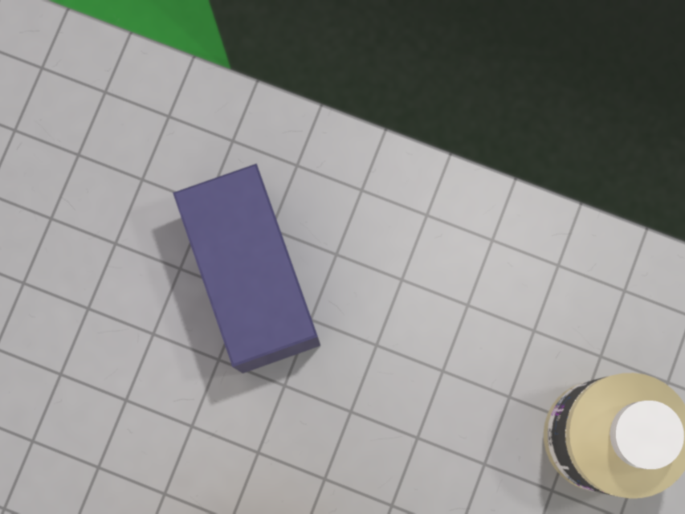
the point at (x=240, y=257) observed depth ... 25 inches.
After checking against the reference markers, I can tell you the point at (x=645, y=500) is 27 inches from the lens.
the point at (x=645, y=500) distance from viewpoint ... 27 inches.
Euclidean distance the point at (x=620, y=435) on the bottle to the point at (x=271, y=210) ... 8 inches.
